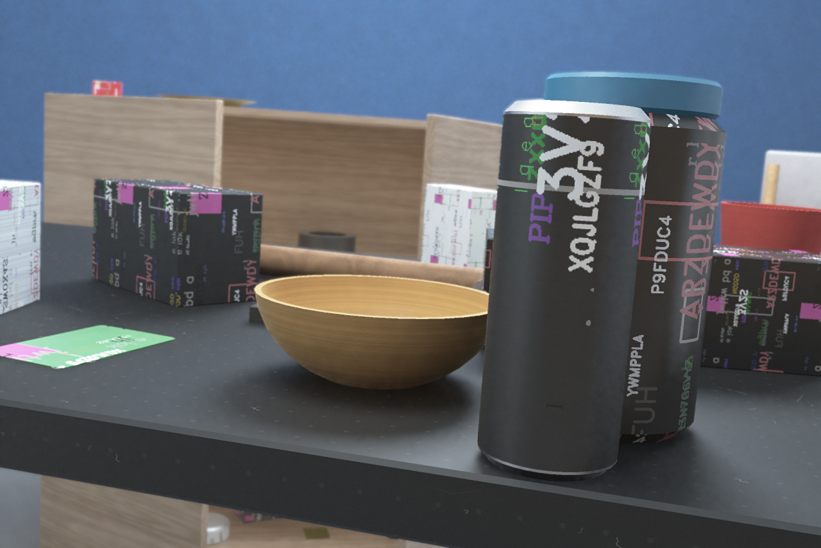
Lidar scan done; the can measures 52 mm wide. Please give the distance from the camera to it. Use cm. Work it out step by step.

Actual size = 5.2 cm, as given
Opposite edges: (489, 284), (634, 296)
Size in pixels = √((634 − 489)² + (296 − 284)²) = 145 px
Focal length ≈ 910 px
Depth = focal length × actual size ÷ size in pixels = 910 × 5.2 ÷ 145 = 32.6 cm
